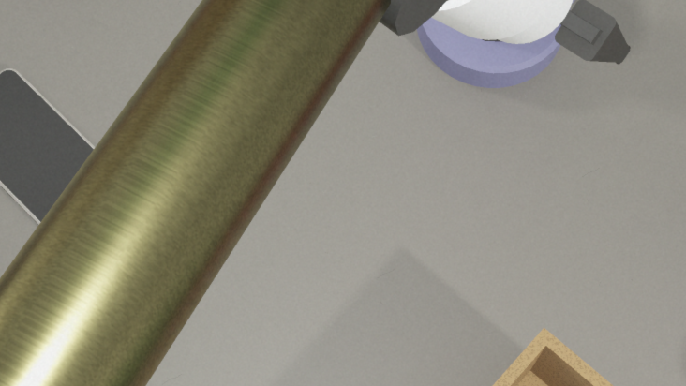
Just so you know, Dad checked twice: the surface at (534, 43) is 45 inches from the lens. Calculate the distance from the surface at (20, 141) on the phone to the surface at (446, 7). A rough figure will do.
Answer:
22 inches
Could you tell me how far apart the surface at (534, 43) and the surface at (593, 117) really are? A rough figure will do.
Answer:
3 inches
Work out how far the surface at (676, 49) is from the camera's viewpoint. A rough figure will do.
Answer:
47 inches
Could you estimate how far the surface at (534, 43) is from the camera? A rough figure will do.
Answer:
45 inches
